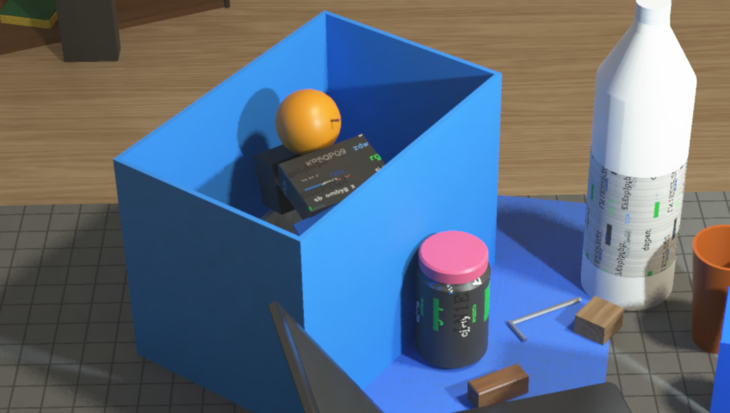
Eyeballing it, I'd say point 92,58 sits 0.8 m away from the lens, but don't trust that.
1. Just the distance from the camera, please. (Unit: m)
3.37 m
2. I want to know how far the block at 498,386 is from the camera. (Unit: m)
1.54 m
